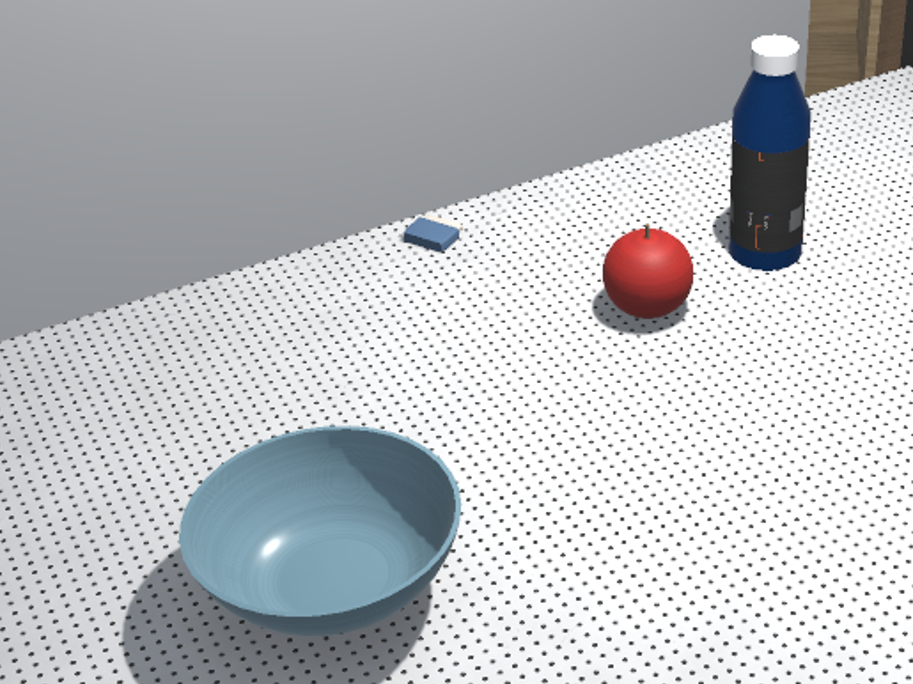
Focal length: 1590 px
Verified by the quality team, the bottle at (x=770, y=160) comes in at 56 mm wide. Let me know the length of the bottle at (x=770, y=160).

182 mm

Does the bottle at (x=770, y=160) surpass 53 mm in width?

yes

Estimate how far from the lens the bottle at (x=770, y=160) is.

1192 mm

